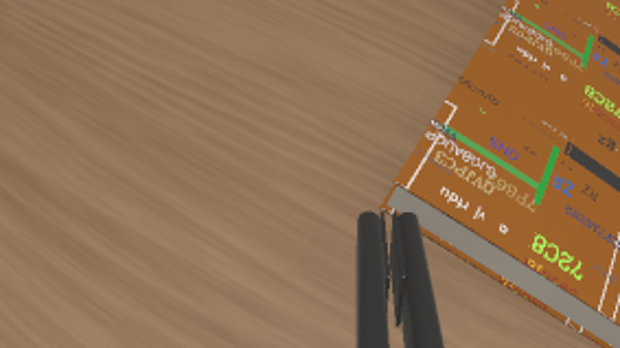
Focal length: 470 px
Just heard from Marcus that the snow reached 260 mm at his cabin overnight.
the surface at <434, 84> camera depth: 181 mm
